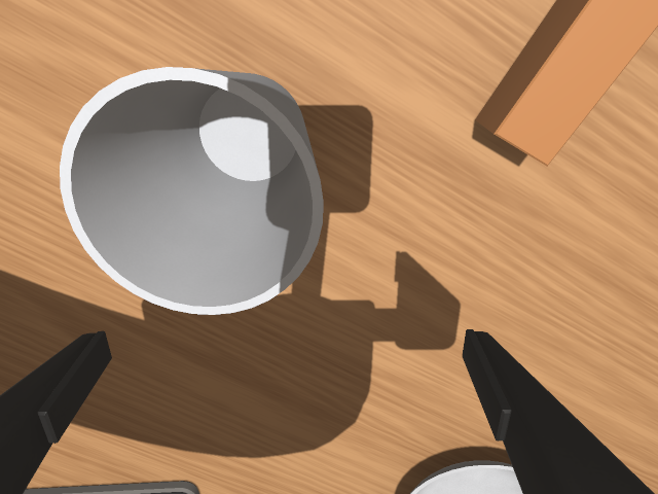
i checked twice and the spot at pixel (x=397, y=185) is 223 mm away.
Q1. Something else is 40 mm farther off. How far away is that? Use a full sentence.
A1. That comes to 263 mm.

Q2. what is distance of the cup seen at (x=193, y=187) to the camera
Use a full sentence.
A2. The depth at the cup seen at (x=193, y=187) is 192 mm.

